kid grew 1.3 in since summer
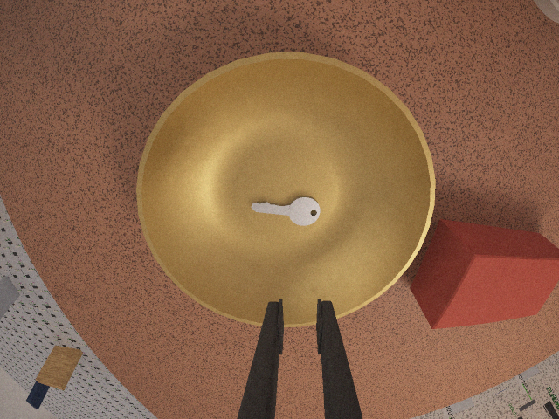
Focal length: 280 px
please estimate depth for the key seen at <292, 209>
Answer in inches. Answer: 6.7 in
